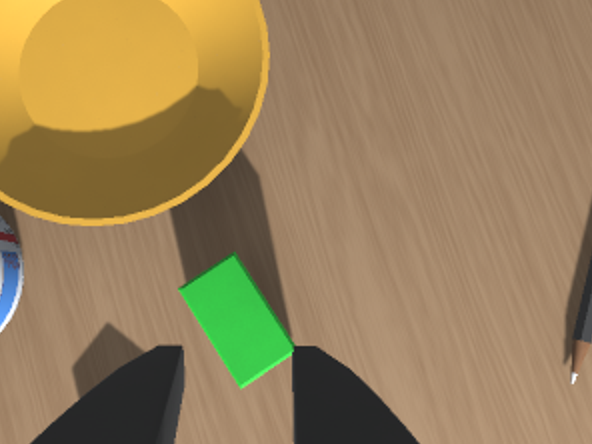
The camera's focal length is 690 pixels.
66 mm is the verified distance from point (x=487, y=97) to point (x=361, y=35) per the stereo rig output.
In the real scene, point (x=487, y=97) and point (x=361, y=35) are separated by 66 mm, point to point.
